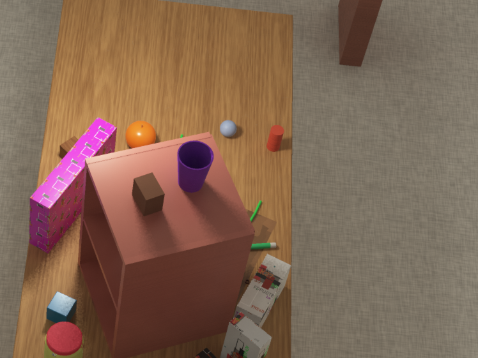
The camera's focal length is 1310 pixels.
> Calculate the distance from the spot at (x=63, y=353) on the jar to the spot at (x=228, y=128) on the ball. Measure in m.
I'd say 0.82 meters.
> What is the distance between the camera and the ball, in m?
Close to 3.3 meters.
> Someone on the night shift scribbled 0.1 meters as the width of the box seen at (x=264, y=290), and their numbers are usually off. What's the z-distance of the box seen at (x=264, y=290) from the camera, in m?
Maybe 2.97 meters.
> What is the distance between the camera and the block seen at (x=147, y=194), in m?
Approximately 2.64 meters.
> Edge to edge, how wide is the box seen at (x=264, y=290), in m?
That'd be about 0.07 meters.
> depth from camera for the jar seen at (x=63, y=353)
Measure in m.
It's about 2.78 meters away.
